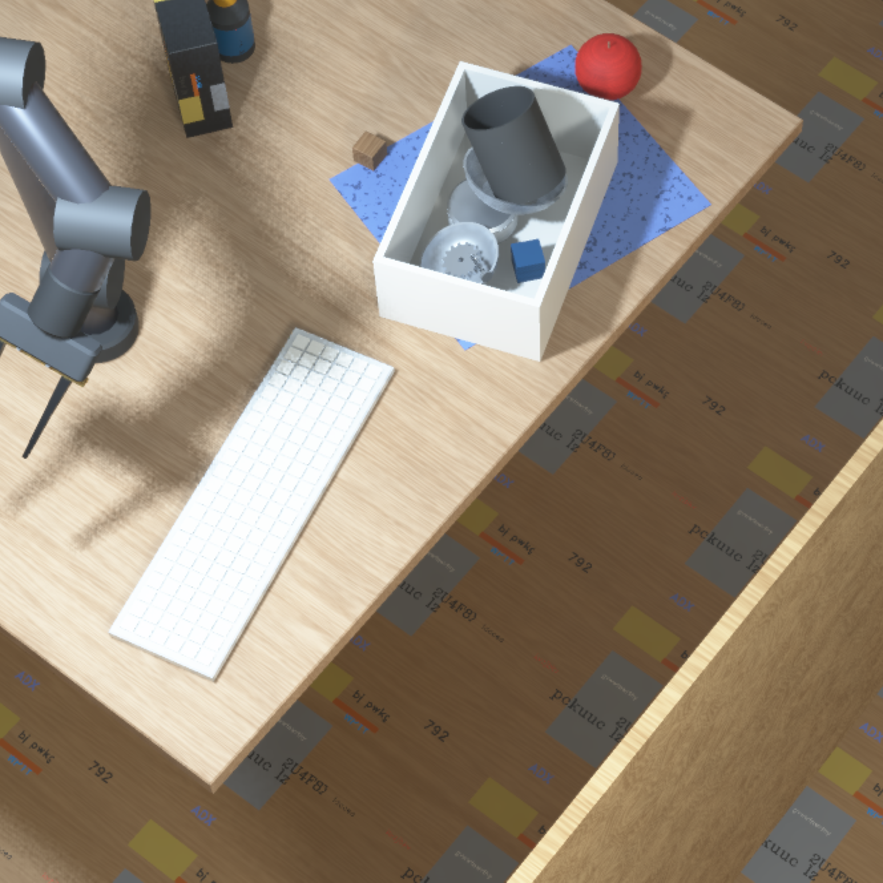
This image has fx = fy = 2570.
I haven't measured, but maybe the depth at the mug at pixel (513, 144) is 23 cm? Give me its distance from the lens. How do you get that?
Real span ≈ 13.9 cm
Edges: (490, 92), (537, 197)
Span in the image = √((537 - 490)² + (197 - 92)²) = 115 px
Distance from the camera = focal length × real span / span in the image = 2570 × 13.9 / 115 = 310.6 cm
